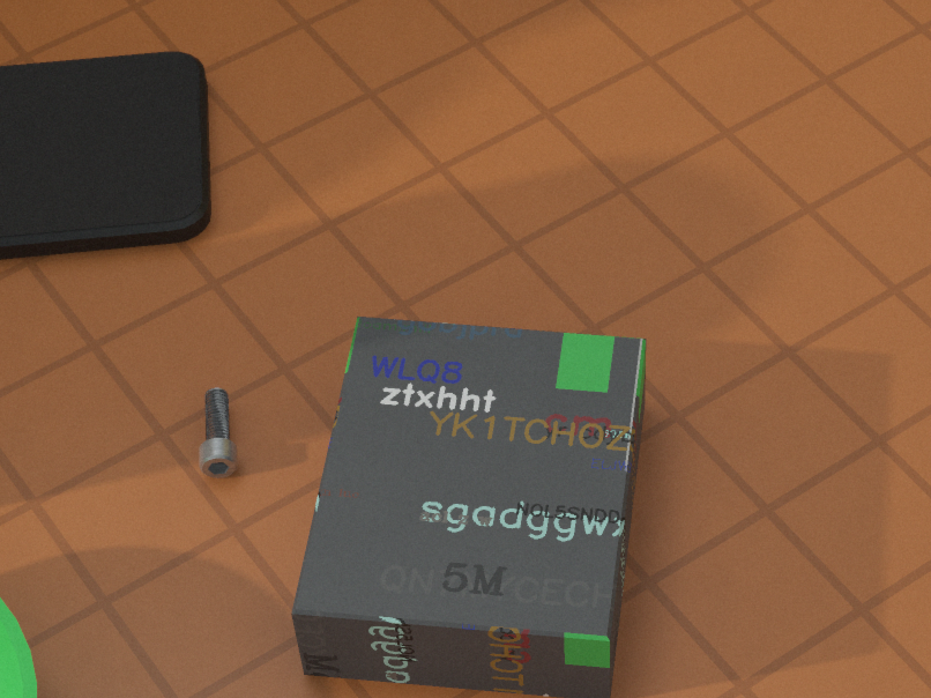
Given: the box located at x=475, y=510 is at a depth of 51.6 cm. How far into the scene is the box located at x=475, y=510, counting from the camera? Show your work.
Distance from the camera = 51.6 cm (as stated)
So the depth is 51.6 cm.
